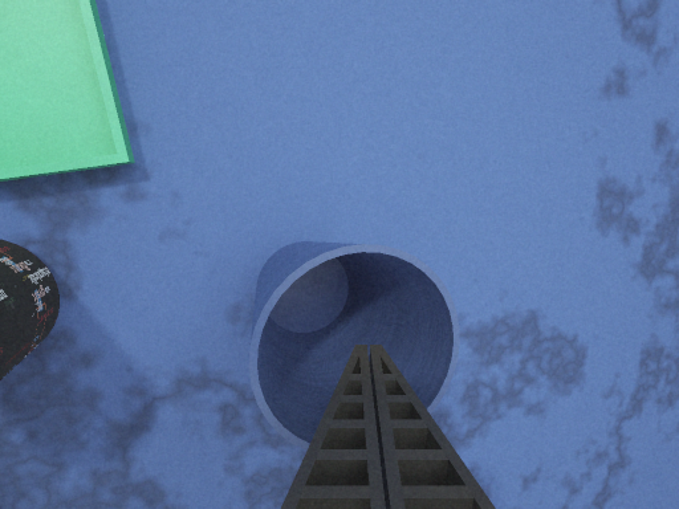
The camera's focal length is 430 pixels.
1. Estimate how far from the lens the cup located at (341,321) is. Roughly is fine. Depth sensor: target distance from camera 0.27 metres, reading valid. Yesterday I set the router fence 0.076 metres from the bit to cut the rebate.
0.27 metres
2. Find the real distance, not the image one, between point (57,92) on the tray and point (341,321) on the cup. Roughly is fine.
about 0.2 metres
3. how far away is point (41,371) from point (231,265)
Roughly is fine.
about 0.12 metres
